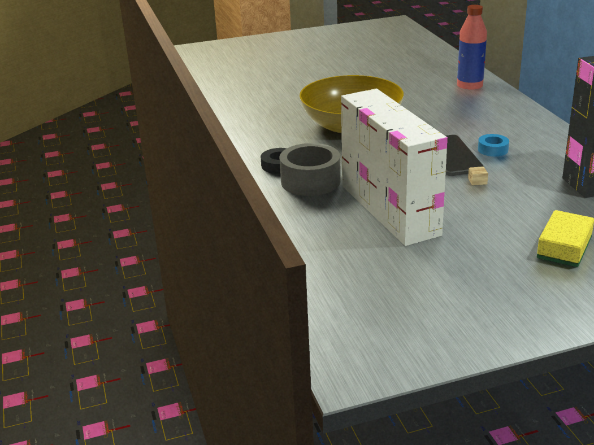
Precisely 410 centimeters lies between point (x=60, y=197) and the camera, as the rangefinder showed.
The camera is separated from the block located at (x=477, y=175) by 180.5 centimeters.
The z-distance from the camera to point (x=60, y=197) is 410 centimeters.
